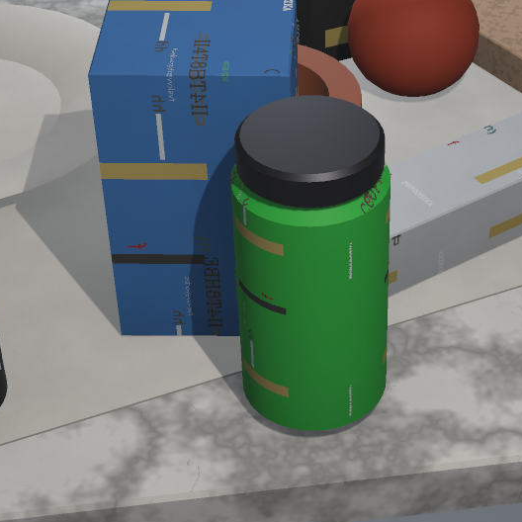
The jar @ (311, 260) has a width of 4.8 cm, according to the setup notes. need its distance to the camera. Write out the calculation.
Actual span = 4.8 cm (as stated)
Edges: (235, 262), (388, 262)
Apparent span = 388 - 235 = 153 px
Focal length ≈ 1470 px
Depth = focal length · actual span / apparent span = 1470 · 4.8 / 153 = 46.1 cm
